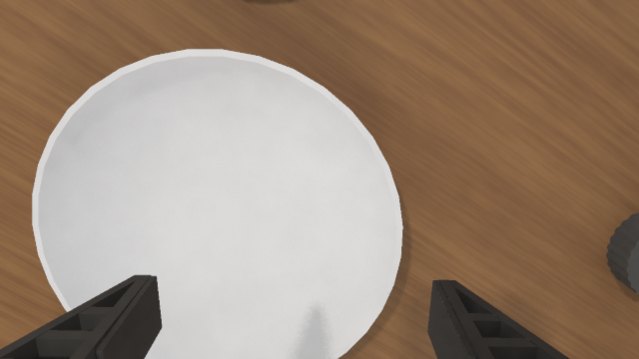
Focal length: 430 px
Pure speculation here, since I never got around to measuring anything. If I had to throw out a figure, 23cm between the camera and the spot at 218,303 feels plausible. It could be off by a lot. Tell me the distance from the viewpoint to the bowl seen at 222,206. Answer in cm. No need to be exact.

26cm

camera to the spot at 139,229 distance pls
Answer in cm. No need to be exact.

26cm

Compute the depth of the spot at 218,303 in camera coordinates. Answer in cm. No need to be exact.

27cm

